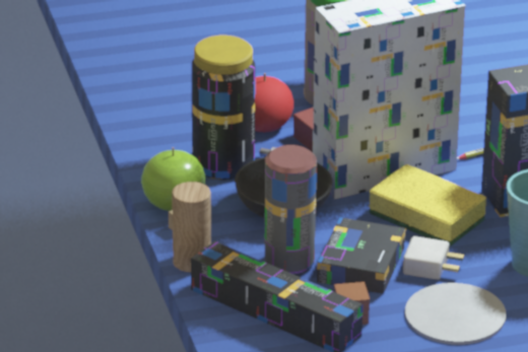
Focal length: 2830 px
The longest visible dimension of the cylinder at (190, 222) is 8 centimeters.
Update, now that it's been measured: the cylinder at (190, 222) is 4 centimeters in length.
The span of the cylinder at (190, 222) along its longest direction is 4 centimeters.
